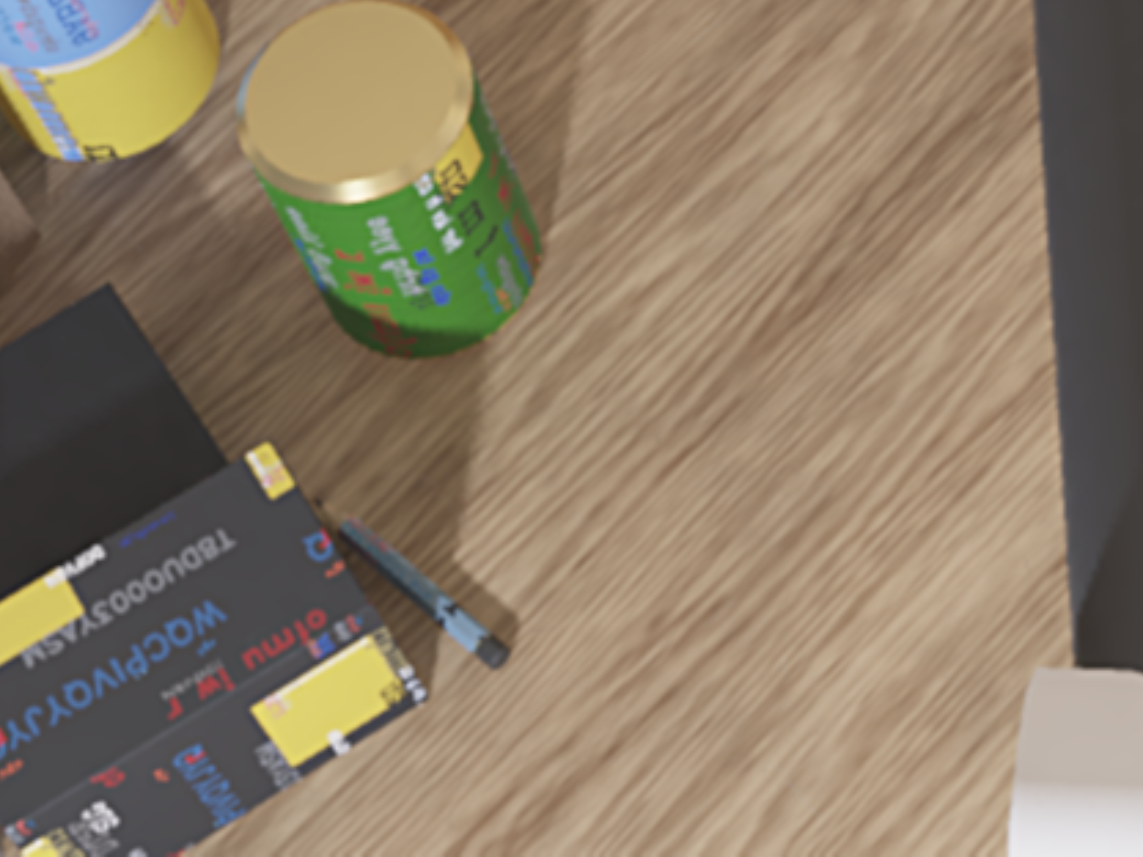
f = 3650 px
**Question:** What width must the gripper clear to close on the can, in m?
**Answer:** 0.072

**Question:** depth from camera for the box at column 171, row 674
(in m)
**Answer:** 1.066

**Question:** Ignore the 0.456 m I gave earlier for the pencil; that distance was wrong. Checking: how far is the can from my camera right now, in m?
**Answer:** 1.103

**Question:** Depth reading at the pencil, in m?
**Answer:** 1.143

